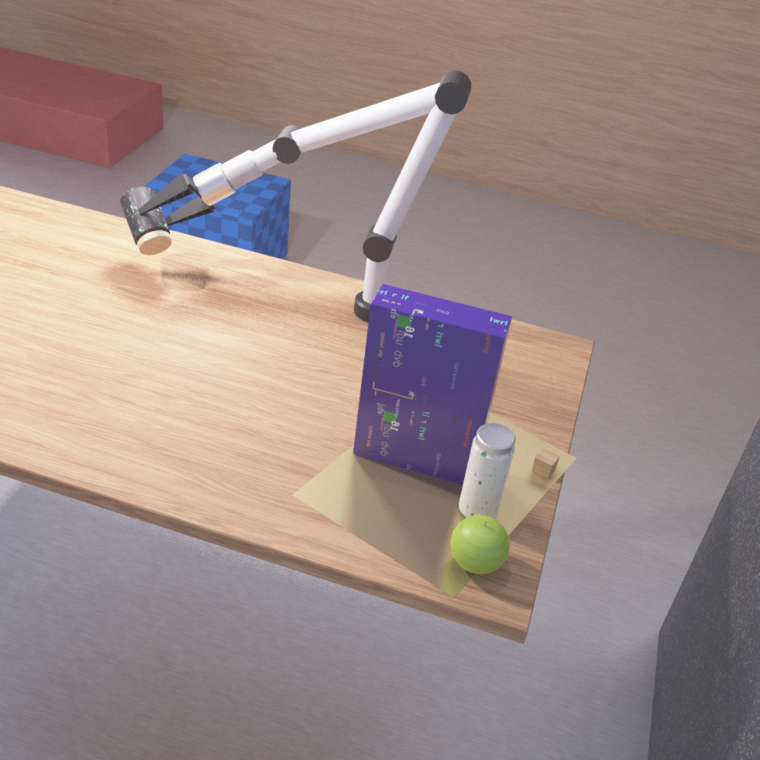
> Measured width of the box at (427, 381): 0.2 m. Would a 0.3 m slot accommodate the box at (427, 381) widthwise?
yep
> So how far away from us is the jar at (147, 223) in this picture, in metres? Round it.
It's 1.8 m away.
